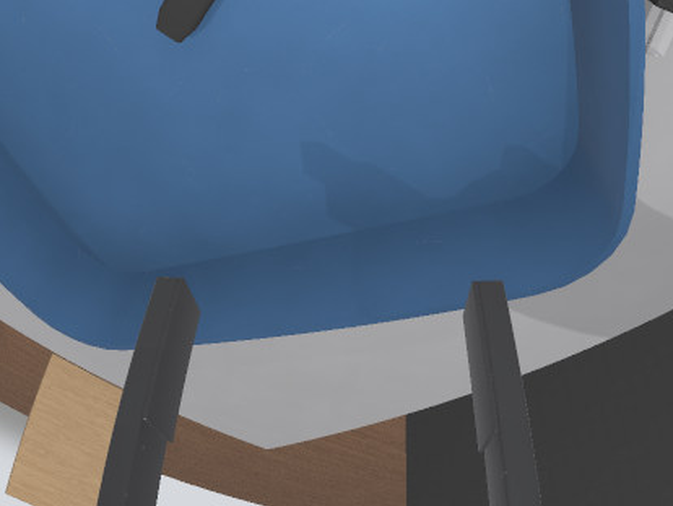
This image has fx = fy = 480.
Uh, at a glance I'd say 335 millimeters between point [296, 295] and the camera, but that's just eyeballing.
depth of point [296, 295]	178 millimeters
